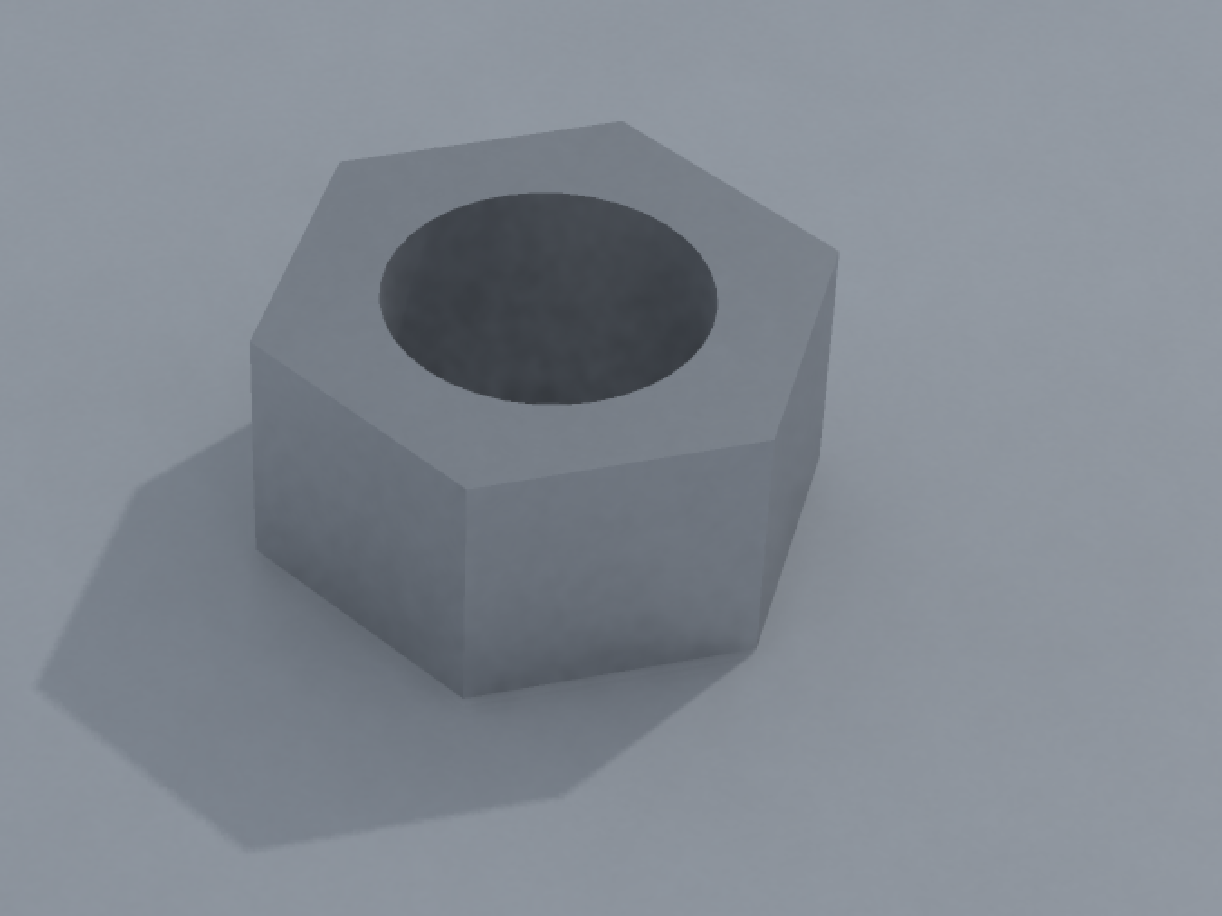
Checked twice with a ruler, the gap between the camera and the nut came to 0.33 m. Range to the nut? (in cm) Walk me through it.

Distance from the camera ≈ 33.0 cm (given)
So the depth is 33.0 cm.
